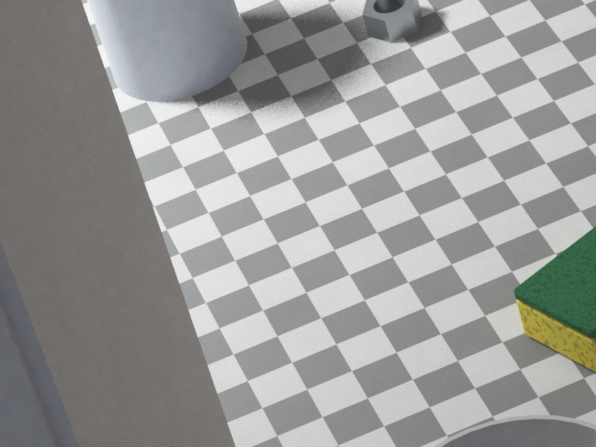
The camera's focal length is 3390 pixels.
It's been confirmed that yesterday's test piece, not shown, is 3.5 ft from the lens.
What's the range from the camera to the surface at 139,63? about 6.9 ft
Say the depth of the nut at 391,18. about 6.9 ft
